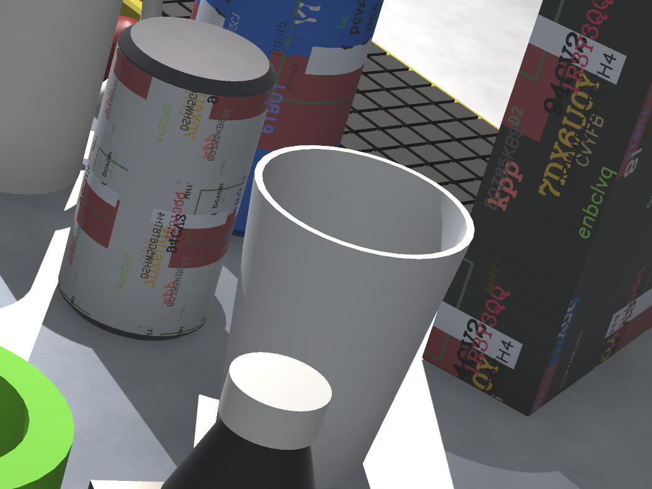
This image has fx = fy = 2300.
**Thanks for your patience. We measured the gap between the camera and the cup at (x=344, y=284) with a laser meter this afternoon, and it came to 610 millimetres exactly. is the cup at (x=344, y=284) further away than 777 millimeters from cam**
No

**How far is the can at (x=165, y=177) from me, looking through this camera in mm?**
Depth: 669 millimeters.

